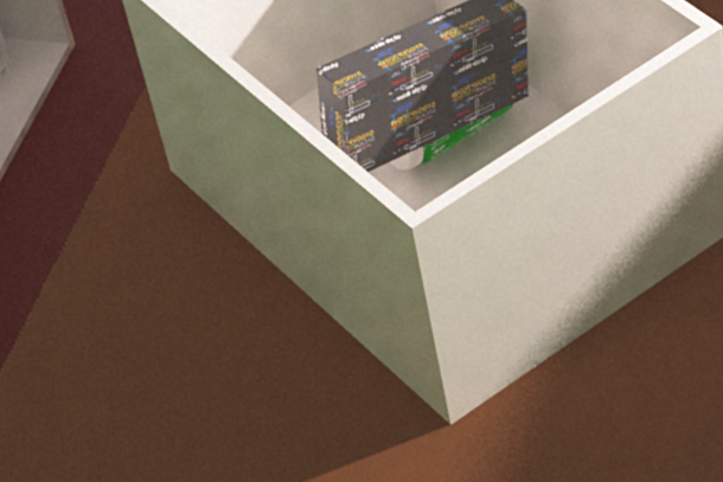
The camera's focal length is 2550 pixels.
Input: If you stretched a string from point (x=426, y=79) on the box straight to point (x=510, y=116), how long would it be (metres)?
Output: 0.18 m
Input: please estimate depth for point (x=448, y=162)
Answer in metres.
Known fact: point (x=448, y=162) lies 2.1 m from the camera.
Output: 2.1 m
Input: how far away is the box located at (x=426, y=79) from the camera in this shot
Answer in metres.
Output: 1.97 m
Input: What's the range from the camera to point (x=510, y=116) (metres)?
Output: 2.13 m
